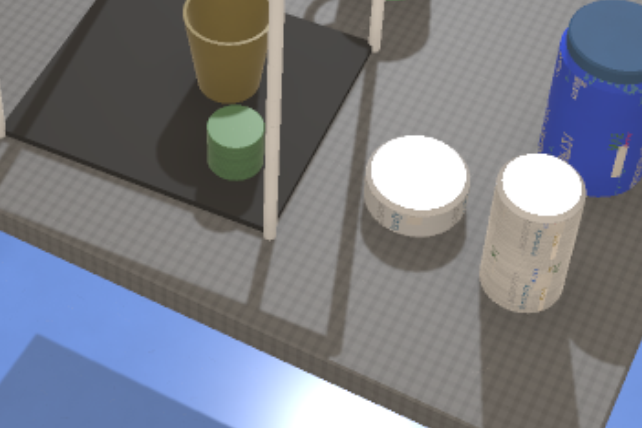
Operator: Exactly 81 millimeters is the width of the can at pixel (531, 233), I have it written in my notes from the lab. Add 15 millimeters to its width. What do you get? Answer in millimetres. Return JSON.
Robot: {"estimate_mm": 96}
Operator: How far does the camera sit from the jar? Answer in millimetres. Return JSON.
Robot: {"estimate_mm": 1597}
